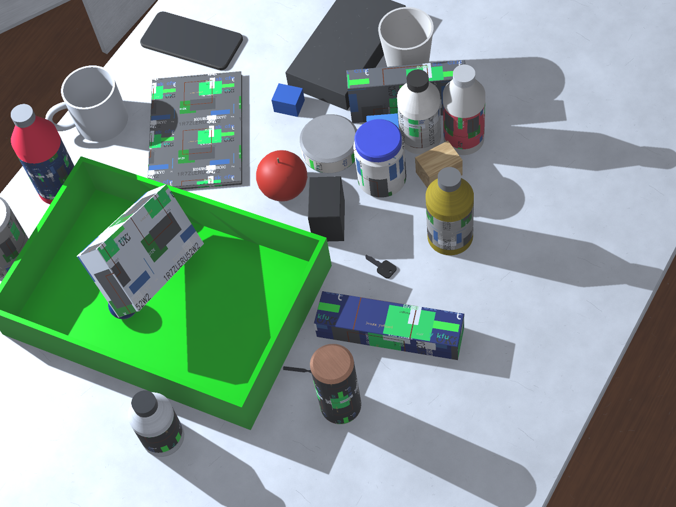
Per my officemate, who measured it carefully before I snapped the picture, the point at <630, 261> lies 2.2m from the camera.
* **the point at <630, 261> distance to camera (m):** 2.2
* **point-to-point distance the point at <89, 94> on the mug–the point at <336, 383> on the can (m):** 0.89
